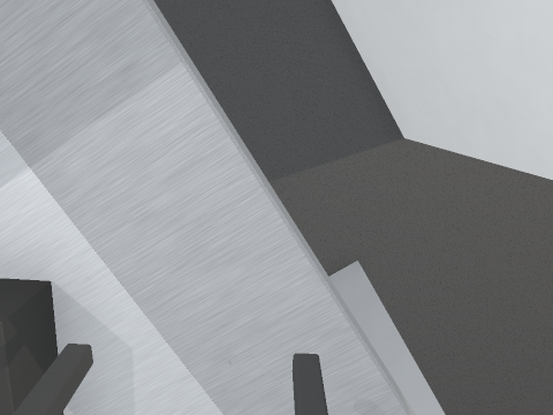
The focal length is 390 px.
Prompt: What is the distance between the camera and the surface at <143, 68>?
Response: 7.7 inches.

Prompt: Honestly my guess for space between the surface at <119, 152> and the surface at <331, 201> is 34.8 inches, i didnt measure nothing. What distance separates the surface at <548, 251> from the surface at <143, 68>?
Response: 51.9 inches.

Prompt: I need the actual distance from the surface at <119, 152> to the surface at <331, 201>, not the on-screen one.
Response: 37.3 inches.

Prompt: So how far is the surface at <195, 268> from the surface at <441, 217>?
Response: 41.5 inches.

